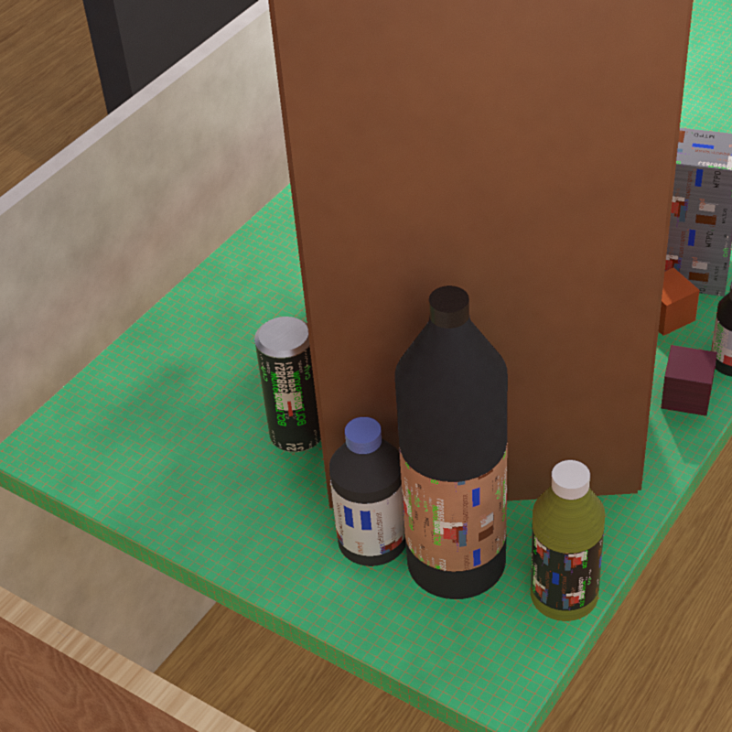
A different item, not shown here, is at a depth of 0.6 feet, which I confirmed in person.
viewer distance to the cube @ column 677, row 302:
4.9 feet.
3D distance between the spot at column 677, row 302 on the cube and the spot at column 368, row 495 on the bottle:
1.4 feet.
